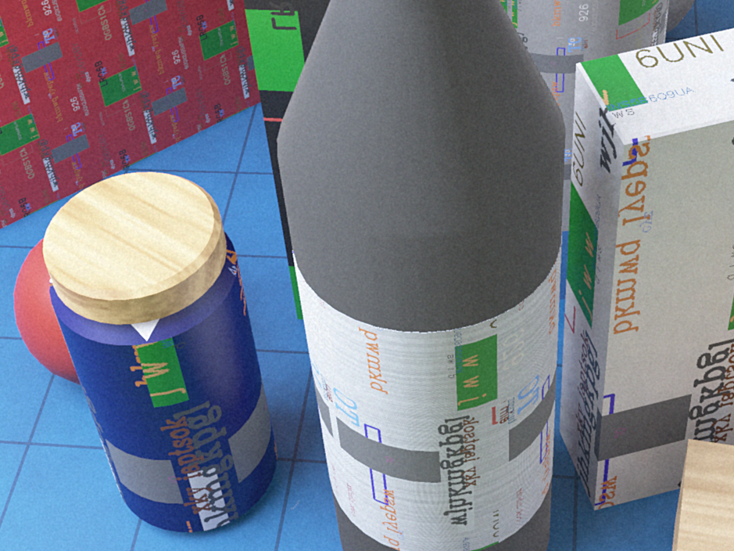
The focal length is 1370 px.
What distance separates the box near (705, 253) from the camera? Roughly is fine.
16 inches.
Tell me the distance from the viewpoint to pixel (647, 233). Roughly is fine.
16 inches.
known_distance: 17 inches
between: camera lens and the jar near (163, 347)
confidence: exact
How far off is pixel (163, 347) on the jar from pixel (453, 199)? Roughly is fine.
5 inches.
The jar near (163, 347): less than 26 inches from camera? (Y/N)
Y.
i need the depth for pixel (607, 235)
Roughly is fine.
16 inches.
